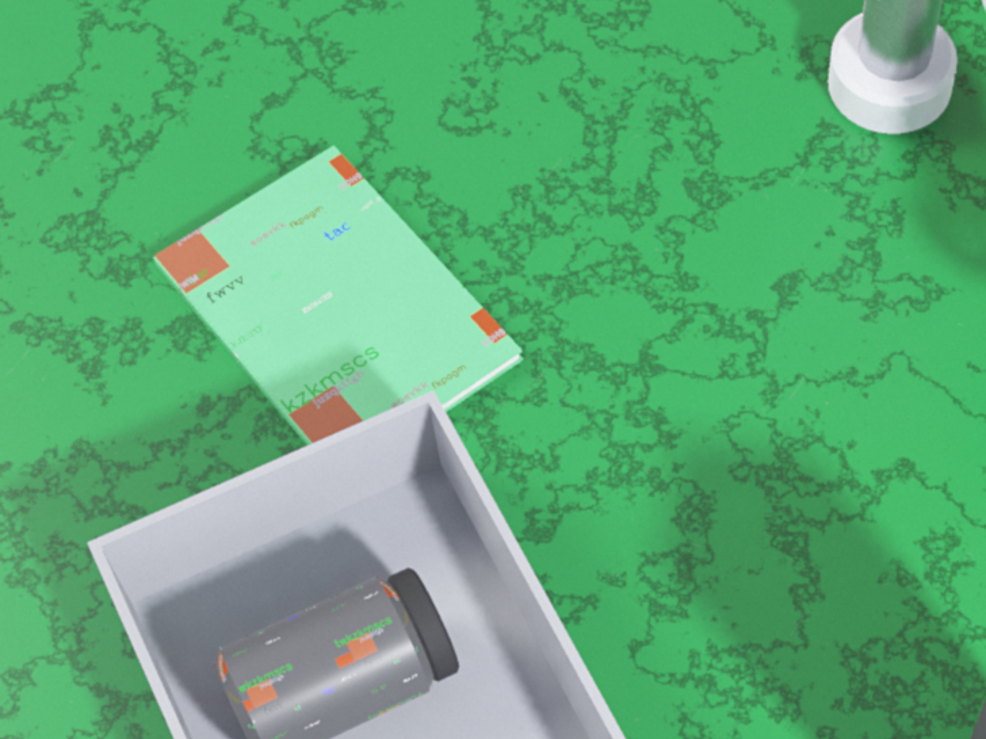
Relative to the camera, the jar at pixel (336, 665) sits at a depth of 1049 millimeters.
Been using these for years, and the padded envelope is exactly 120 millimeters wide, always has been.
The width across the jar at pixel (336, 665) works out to 66 millimeters.
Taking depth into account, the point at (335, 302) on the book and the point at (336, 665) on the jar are 267 millimeters apart.
